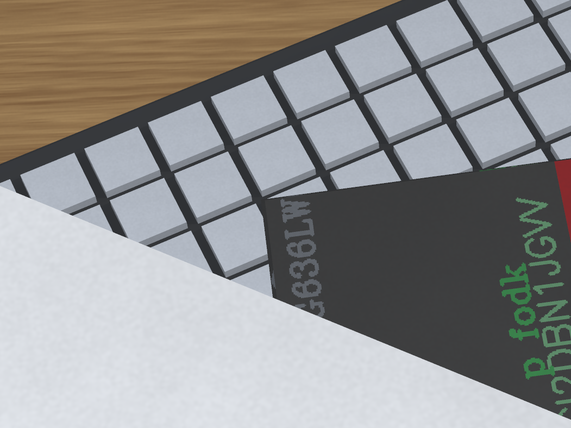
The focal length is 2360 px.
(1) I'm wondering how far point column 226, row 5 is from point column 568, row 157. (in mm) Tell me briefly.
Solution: Around 120 mm, point to point.
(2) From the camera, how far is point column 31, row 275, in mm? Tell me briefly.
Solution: Maybe 270 mm.
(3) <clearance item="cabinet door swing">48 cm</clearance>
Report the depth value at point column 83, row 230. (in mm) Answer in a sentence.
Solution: It's about 273 mm away.
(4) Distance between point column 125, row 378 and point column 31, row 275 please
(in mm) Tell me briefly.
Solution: Roughly 18 mm.
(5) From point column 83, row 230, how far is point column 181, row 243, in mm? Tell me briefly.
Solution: Close to 358 mm.
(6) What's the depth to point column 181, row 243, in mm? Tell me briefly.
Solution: Roughly 631 mm from the viewpoint.
